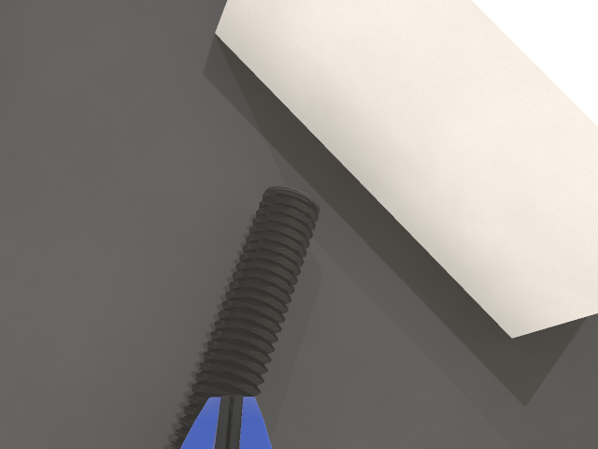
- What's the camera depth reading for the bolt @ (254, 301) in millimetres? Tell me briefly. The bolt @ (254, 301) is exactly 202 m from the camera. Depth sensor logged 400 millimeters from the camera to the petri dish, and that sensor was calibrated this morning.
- That 202 m doesn't fit this picture. I'd estimate 202 millimeters.
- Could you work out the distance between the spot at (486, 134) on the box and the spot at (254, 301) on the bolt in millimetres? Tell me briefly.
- Looks like 82 millimeters.
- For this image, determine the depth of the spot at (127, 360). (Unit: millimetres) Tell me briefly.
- The depth is 207 millimeters.
